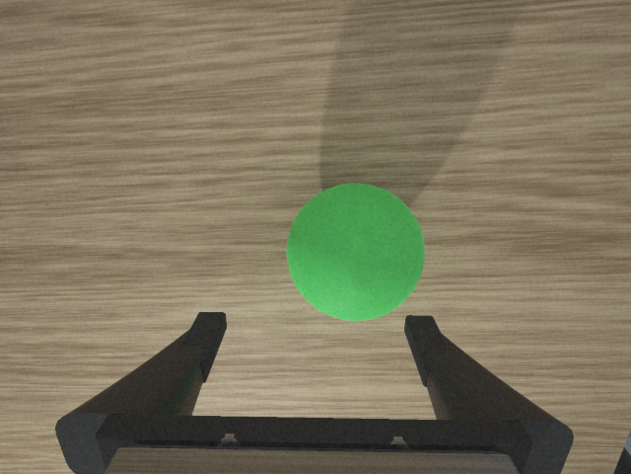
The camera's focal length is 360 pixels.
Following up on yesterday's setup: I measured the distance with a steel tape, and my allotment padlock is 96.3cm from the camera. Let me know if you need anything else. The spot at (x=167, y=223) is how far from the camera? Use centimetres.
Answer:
21.7
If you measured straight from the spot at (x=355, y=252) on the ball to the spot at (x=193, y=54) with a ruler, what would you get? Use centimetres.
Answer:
12.7
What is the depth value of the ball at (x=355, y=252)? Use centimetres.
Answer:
14.6
